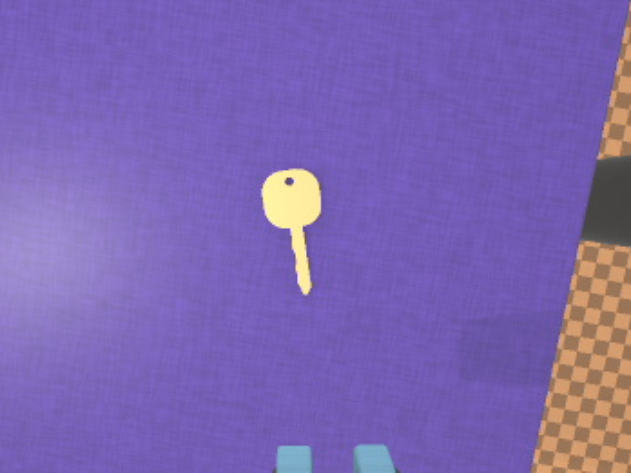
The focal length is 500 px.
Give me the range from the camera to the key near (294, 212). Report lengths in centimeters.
22.9
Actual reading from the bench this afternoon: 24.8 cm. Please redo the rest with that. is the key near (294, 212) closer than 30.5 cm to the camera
yes
